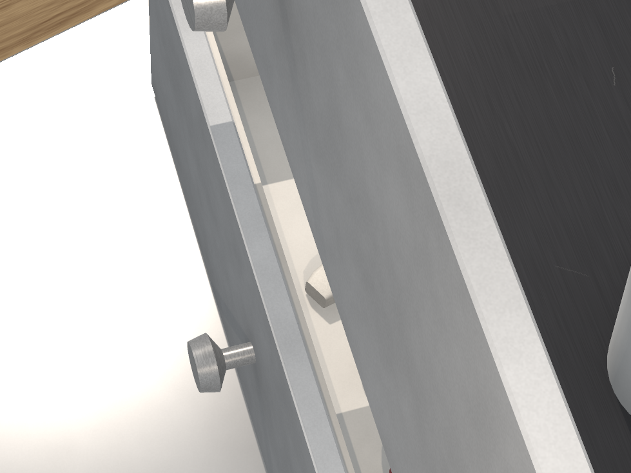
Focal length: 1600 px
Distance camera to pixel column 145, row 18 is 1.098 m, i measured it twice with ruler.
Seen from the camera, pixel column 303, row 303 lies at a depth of 0.999 m.
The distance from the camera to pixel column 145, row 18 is 1.098 m.
